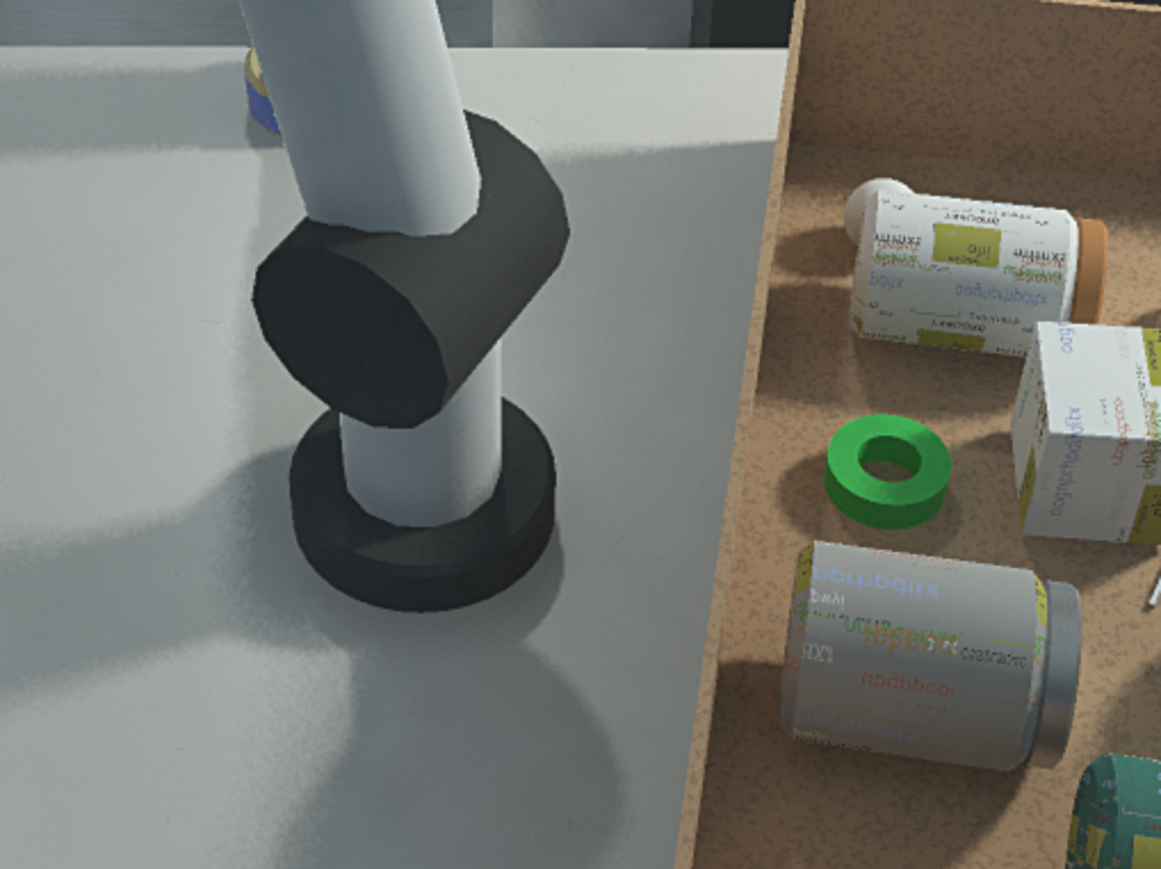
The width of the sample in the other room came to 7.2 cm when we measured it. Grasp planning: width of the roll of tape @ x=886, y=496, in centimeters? 6.2 cm.
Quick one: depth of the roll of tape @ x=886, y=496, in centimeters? 103.9 cm.
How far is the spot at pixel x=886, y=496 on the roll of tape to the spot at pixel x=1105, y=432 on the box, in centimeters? 11.1 cm.
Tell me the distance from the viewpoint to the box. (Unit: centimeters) 98.6 cm.
